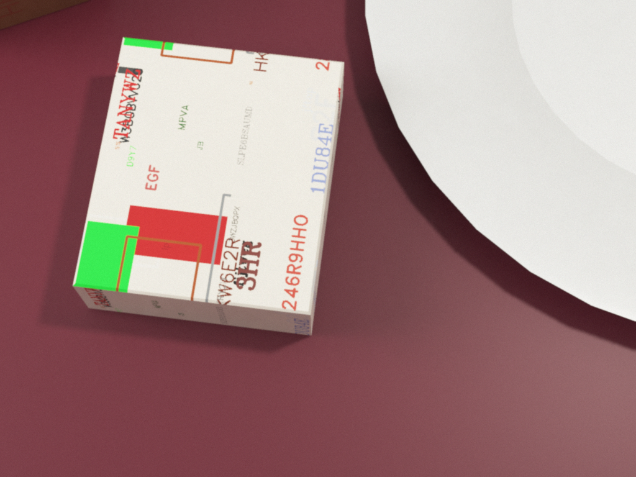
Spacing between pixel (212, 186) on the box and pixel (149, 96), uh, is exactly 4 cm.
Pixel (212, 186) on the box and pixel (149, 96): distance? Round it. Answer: 4 cm.
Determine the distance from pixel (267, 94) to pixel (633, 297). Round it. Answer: 14 cm.
